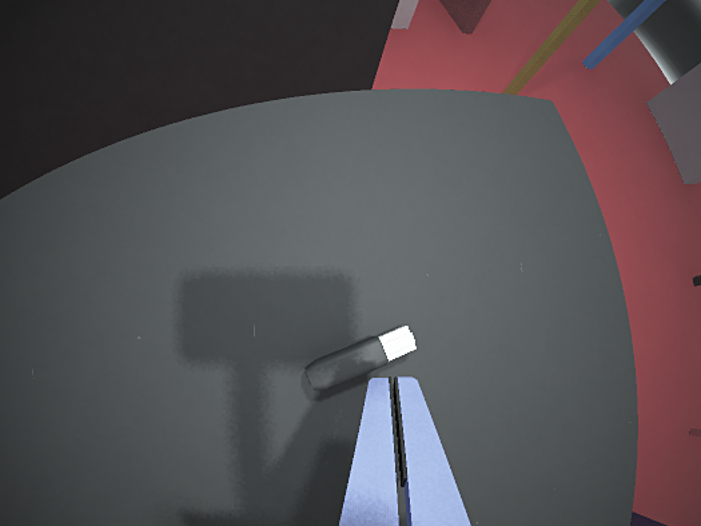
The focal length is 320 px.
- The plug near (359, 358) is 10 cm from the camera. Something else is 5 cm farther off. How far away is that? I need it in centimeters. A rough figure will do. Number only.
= 15
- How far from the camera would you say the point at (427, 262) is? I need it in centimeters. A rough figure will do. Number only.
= 12
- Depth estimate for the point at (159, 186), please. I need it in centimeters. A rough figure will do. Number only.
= 11
